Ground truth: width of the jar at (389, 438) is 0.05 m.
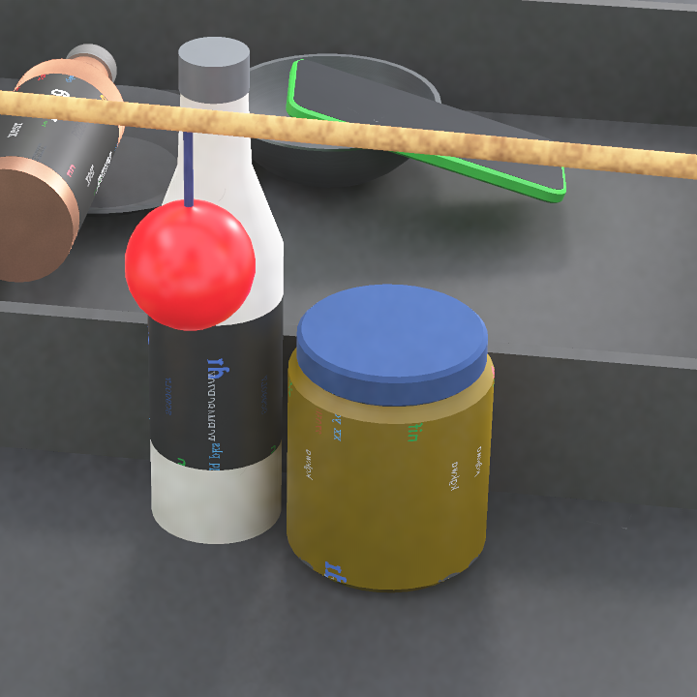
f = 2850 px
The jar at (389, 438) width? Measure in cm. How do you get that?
Physical span = 5.0 cm (from the question)
Answer: 5.0 cm
